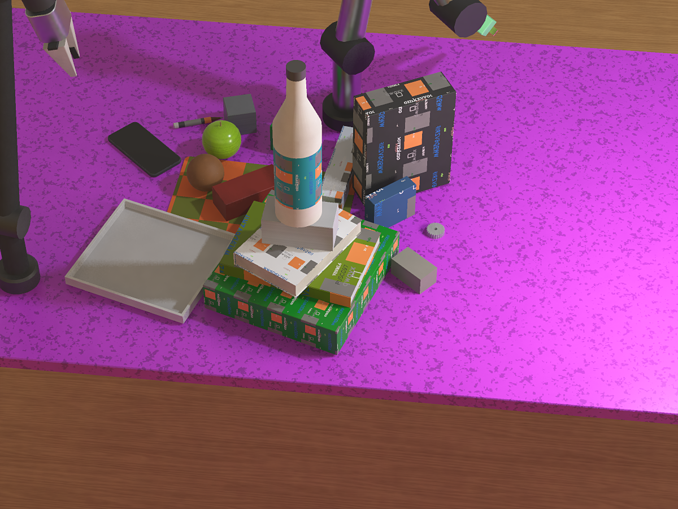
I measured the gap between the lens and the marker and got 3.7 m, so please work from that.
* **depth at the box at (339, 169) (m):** 3.5
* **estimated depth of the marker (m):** 3.7
